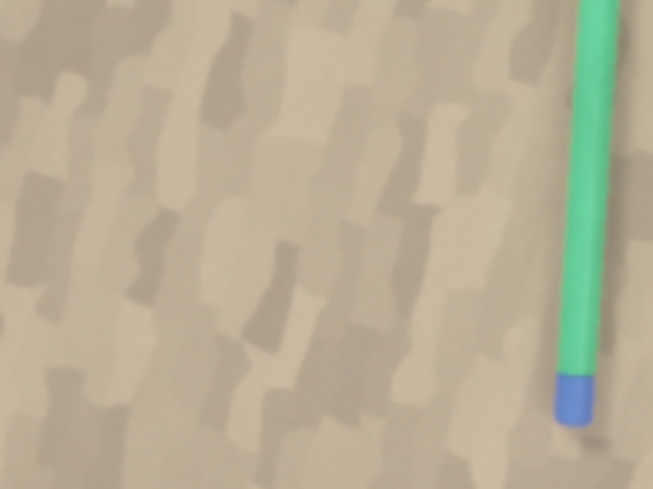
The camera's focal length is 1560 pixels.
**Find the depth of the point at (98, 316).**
~16.8 inches

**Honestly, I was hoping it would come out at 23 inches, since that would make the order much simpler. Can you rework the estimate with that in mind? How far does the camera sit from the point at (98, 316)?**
~16.8 inches

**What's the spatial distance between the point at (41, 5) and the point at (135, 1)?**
~1 inch

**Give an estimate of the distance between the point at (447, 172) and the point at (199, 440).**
~3.9 inches

